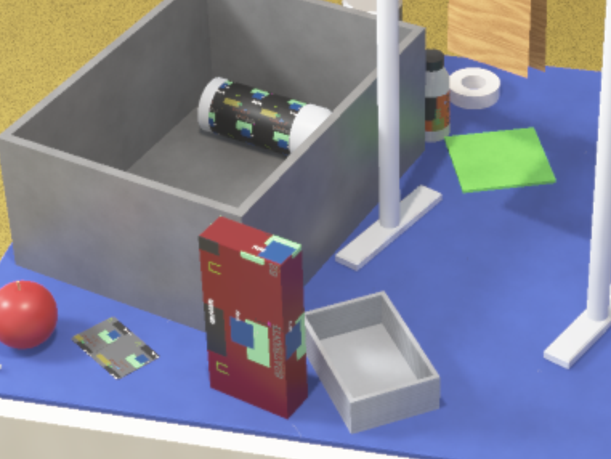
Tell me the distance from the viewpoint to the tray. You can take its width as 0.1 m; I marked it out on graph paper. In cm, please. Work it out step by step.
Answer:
True size = 10.0 cm (given)
Edges: (324, 387), (412, 337)
Size in the image = √((412 - 324)² + (387 - 337)²) = 101 px
Focal length ≈ 1890 px
Depth = focal length · true size / size in the image = 1890 · 10.0 / 101 = 187.1 cm
